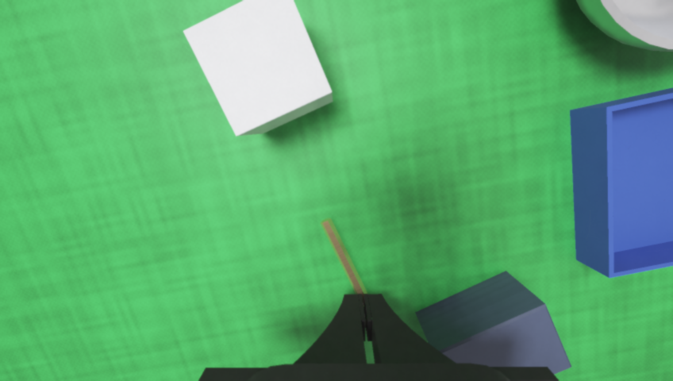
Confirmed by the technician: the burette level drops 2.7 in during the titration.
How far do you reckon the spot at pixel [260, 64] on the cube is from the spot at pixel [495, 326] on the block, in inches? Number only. 5.3
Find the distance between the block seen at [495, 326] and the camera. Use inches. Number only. 4.6
